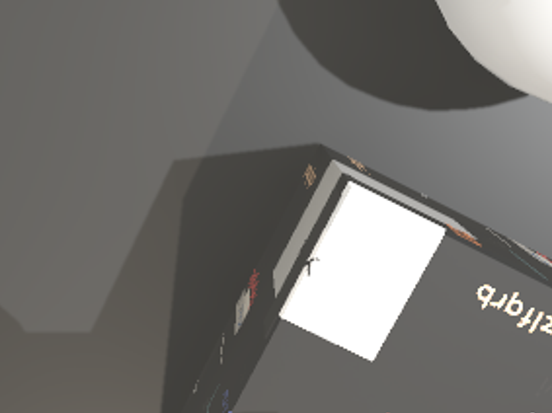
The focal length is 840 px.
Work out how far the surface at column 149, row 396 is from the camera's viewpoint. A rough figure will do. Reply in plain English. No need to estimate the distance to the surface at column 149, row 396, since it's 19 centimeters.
The z-distance from the camera to the surface at column 149, row 396 is 19 centimeters.
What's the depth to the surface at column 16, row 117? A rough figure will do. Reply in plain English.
The scene depth at the surface at column 16, row 117 is 18 centimeters.
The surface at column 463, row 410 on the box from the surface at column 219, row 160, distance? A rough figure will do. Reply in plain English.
The direct distance between the surface at column 463, row 410 on the box and the surface at column 219, row 160 works out to 8 centimeters.
